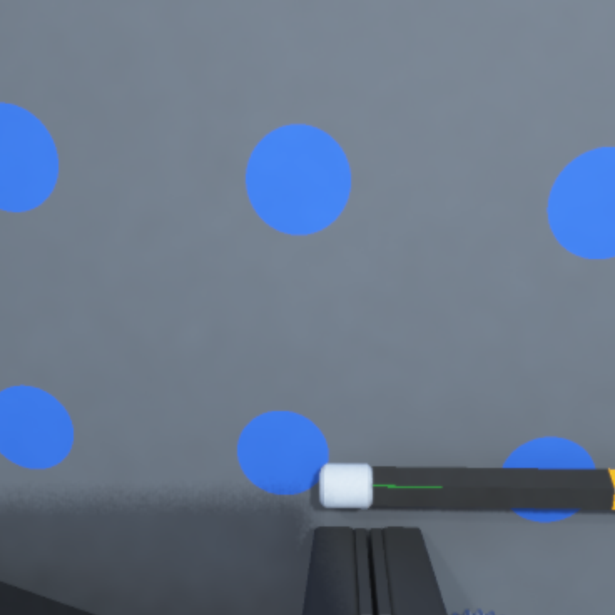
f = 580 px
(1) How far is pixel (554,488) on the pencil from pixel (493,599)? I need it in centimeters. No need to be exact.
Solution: Taking depth into account, pixel (554,488) on the pencil and pixel (493,599) are 4 cm apart.
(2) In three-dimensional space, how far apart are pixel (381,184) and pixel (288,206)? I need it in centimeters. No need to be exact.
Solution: In the real scene, pixel (381,184) and pixel (288,206) are separated by 2 cm, point to point.
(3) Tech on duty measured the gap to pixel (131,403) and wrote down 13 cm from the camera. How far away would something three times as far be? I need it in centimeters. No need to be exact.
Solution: That would be 39 cm.
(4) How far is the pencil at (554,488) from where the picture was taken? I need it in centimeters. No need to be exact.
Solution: Relative to the camera, the pencil at (554,488) sits at a depth of 11 cm.
